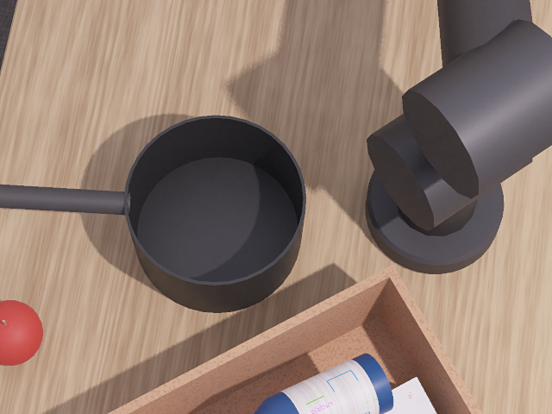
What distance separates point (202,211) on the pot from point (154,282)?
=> Around 0.09 m.
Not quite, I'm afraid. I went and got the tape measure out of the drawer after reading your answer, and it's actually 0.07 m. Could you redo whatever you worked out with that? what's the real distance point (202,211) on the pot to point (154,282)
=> 0.07 m.
